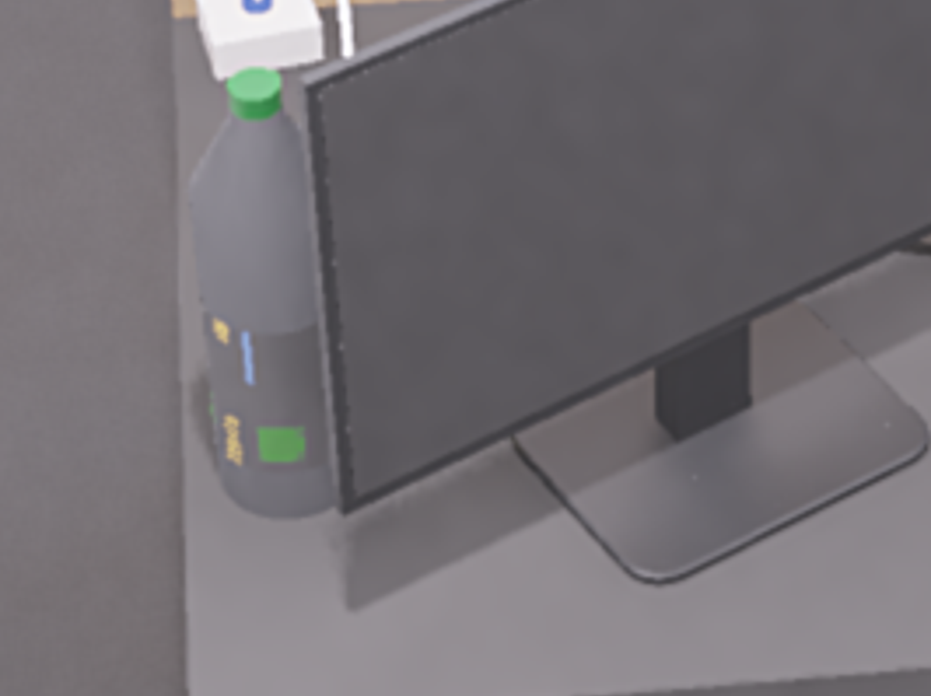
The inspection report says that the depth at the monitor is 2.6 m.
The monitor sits 2.6 m from the camera.
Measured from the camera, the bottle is 2.6 m away.
